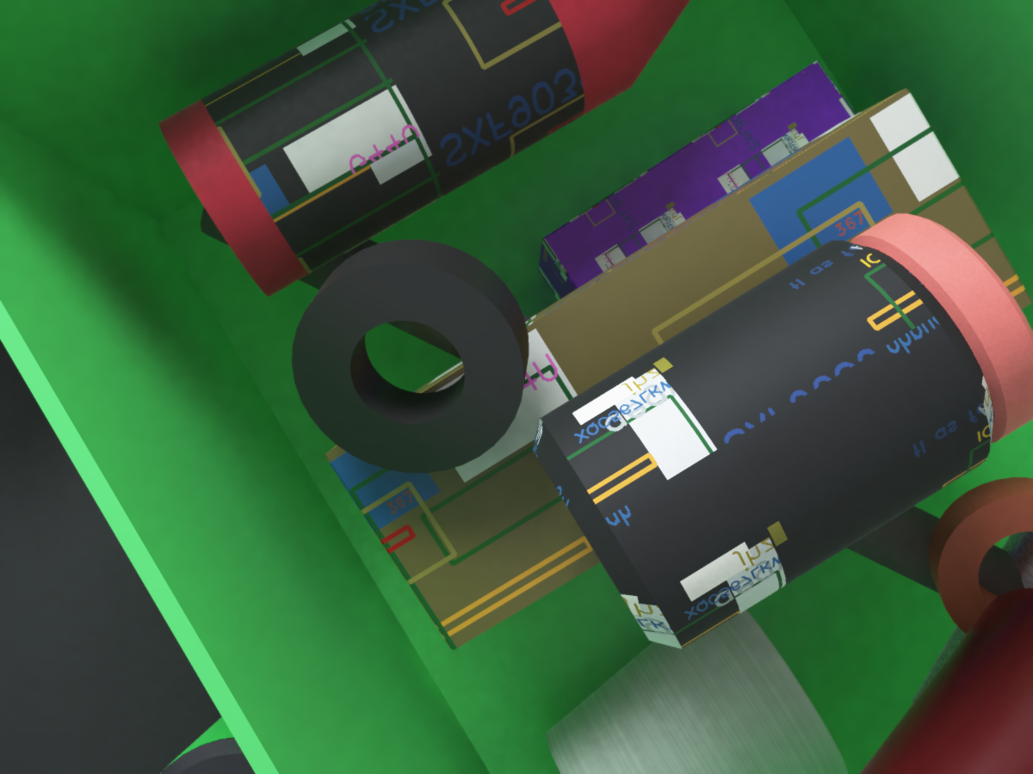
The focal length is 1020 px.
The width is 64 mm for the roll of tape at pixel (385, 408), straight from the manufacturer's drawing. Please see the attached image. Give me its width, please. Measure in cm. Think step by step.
True size = 6.4 cm (as stated)
Answer: 6.4 cm
